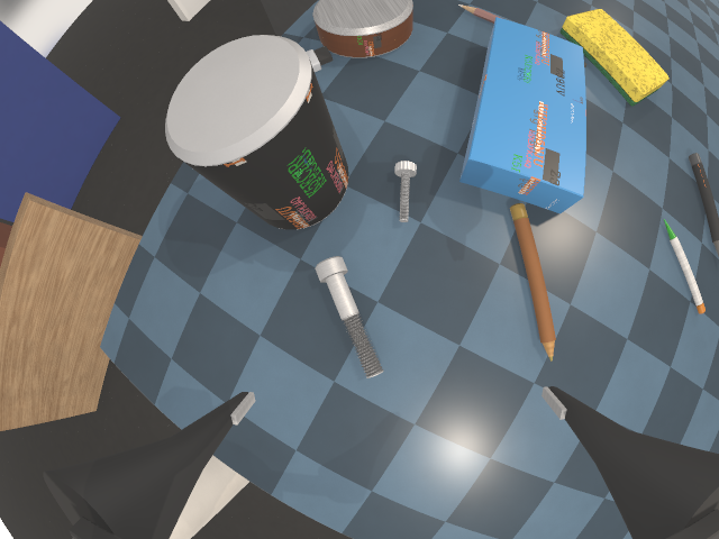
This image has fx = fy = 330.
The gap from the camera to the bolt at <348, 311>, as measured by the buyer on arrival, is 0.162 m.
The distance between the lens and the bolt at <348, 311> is 0.162 m.
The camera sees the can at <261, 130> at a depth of 0.095 m.
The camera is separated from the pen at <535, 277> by 0.155 m.
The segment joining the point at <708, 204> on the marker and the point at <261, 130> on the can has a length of 0.297 m.
